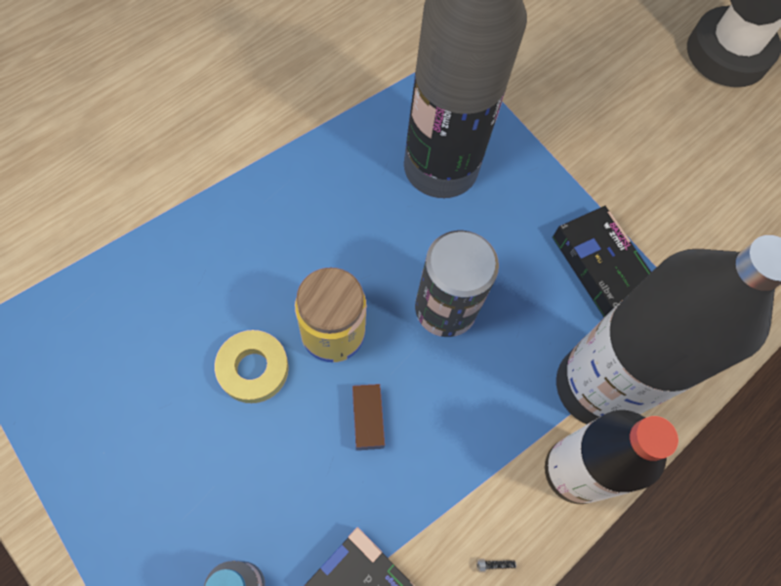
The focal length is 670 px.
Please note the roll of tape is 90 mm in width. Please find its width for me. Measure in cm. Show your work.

True size ≈ 9.0 cm (as stated)
No estimate is needed, so the answer is 9.0 cm.
